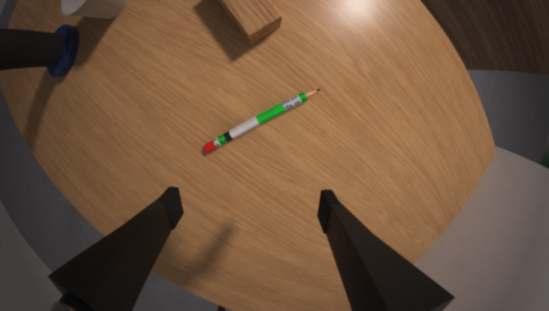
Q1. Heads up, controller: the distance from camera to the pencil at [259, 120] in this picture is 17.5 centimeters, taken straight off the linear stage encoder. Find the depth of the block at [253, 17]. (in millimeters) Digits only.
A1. 131

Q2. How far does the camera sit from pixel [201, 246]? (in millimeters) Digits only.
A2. 227

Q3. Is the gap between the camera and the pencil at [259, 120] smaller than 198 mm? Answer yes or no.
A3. yes

